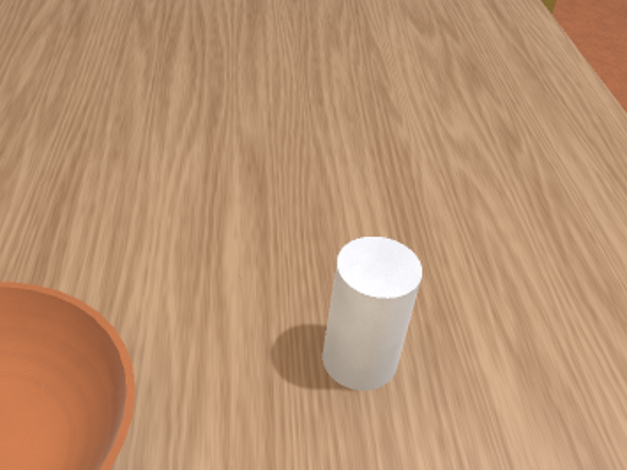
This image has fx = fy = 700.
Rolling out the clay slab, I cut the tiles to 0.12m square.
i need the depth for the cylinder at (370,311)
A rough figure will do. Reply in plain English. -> The cylinder at (370,311) sits about 0.26m away.
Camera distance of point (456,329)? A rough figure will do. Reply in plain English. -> 0.33m, roughly.
